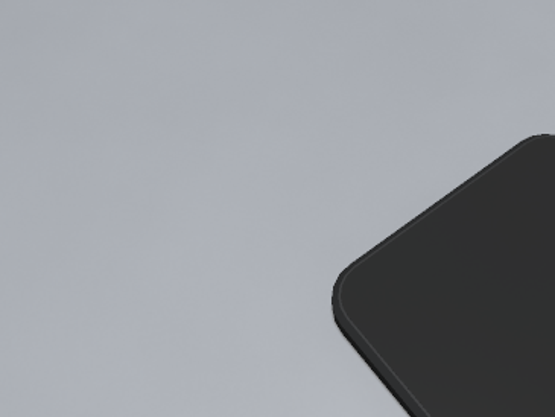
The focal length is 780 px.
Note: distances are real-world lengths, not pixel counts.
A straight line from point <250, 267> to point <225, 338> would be 1.8 cm long.
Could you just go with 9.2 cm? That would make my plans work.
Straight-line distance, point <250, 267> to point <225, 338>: 1.8 cm.
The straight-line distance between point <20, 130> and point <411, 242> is 10.4 cm.
